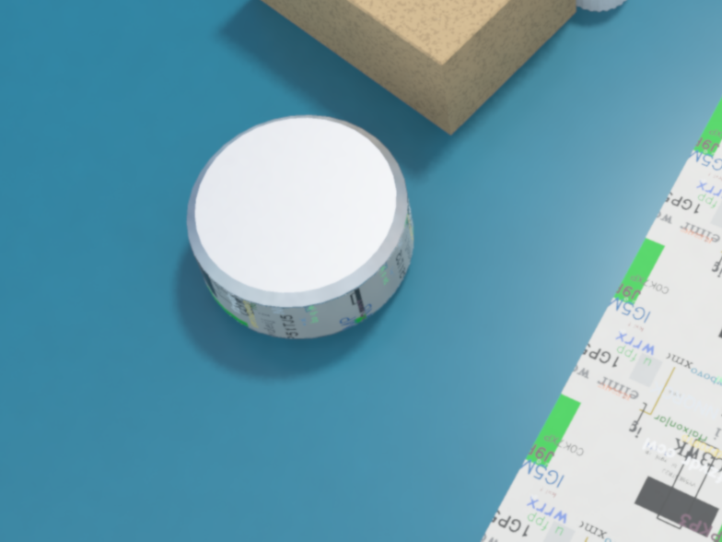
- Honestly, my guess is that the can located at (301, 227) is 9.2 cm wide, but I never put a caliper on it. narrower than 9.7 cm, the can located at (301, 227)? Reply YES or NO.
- YES.
